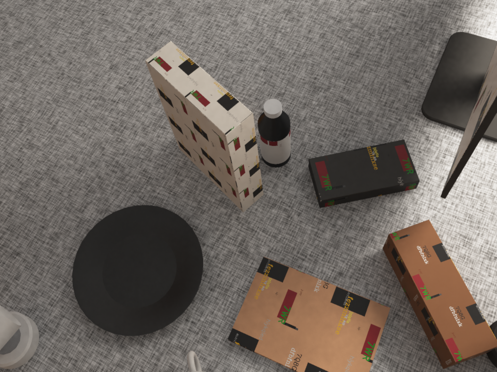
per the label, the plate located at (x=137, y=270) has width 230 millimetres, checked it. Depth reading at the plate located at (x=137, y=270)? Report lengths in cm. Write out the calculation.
True span = 23.0 cm (your figure)
Edges: (89, 319), (186, 222)
Span in the image = sqrt((186 - 89)^2 + (319 - 222)^2) = 137 px
Focal length ≈ 560 px
Depth = focal length * true span / span in the image = 560 * 23.0 / 137 = 94.0 cm
